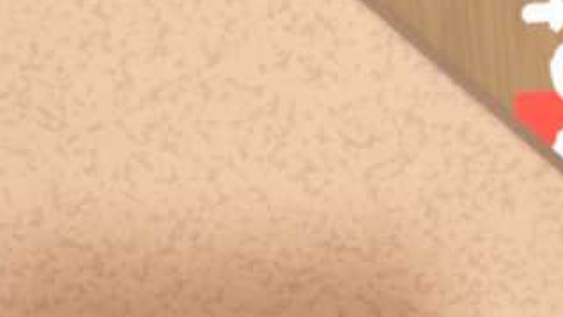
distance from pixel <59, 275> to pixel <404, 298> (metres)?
~0.062 metres
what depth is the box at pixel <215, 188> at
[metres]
~0.175 metres
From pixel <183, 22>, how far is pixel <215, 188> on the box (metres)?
~0.03 metres
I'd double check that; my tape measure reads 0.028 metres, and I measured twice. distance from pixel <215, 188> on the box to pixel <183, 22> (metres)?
0.028 metres
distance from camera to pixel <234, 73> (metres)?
~0.16 metres
